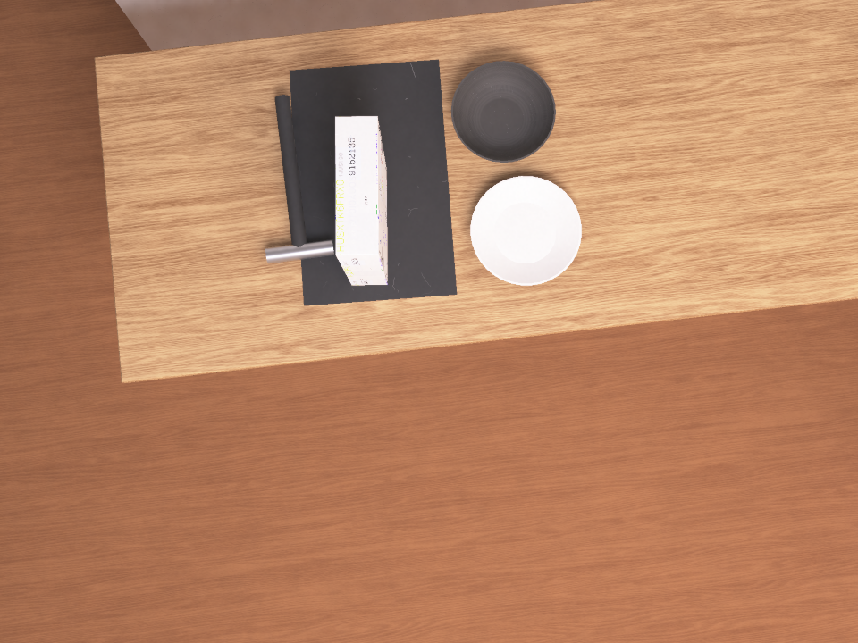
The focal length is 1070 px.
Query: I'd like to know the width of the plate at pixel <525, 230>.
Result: Roughly 0.18 meters.
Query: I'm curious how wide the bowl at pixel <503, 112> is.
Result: Roughly 0.17 meters.
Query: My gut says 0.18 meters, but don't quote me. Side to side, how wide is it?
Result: Roughly 0.17 meters.
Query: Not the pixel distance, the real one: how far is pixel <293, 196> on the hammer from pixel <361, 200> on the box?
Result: Roughly 0.3 meters.
